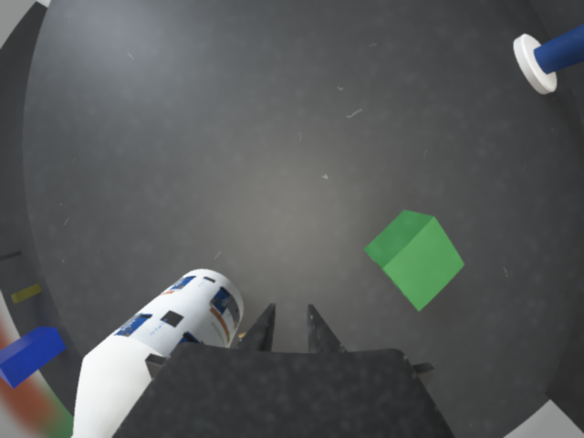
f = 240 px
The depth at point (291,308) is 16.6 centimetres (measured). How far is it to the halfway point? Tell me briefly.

It works out to 8.3 centimetres.

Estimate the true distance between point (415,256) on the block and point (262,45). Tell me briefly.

It comes to 17.7 centimetres.

